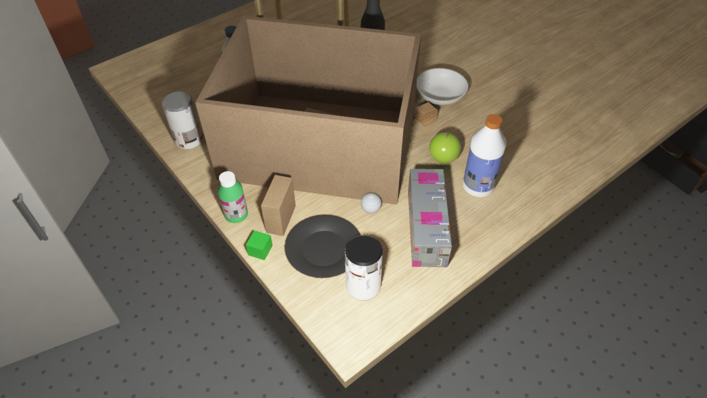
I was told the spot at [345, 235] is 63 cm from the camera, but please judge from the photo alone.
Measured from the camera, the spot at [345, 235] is 117.2 cm away.
